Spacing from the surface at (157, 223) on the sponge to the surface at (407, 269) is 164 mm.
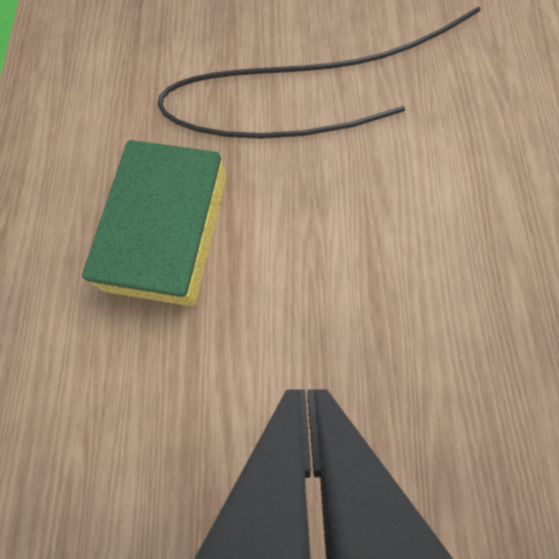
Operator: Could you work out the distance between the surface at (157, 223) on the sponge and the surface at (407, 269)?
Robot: 164 mm
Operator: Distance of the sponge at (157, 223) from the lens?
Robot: 256 mm
